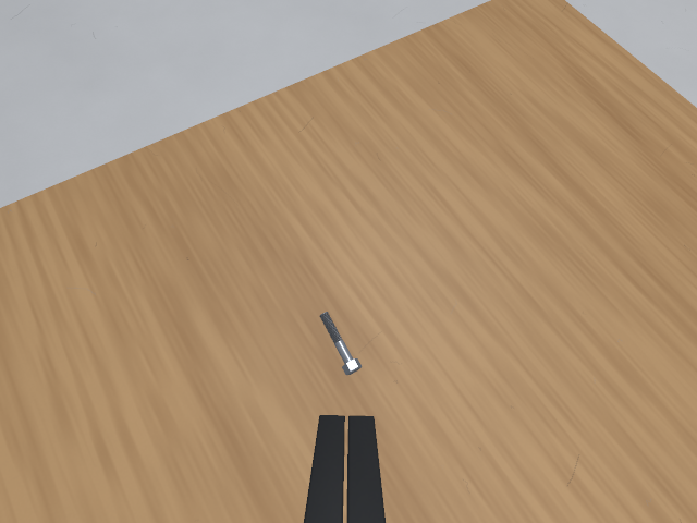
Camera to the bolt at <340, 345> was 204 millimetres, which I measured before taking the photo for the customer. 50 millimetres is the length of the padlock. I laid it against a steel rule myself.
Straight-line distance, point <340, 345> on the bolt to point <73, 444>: 121 millimetres.
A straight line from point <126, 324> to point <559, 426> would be 209 millimetres long.
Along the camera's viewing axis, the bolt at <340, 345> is 204 millimetres out.
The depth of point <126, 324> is 208 millimetres.
